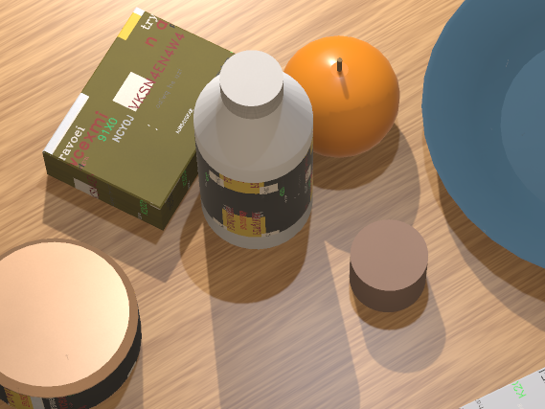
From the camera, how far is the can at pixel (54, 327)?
Approx. 46.2 inches
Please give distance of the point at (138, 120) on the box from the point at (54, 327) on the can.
Approx. 4.9 inches
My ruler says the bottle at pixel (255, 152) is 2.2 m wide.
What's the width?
2.2 m can't be right. It looks like about 2.2 inches.
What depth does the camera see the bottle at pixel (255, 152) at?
Approx. 45.1 inches
